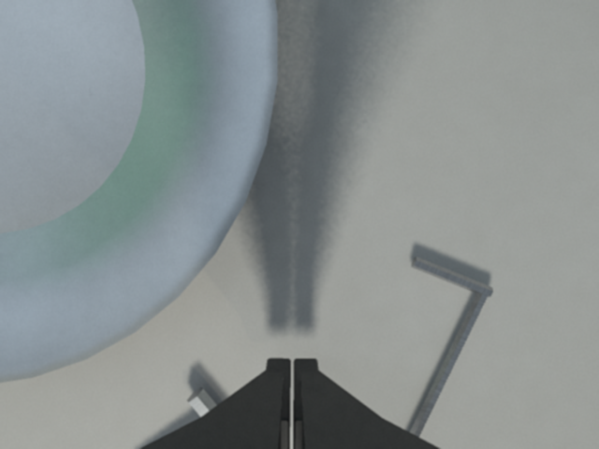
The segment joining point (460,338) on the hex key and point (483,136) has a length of 0.06 meters.
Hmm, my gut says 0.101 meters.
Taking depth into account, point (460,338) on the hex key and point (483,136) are 0.06 meters apart.
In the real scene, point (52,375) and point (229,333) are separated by 0.056 meters, point to point.
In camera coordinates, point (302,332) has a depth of 0.135 meters.
